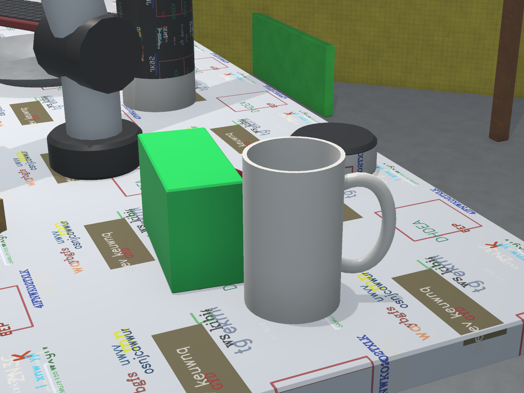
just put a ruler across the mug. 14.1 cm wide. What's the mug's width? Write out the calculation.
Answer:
Actual span ≈ 14.1 cm, as given
So the width is 14.1 cm.
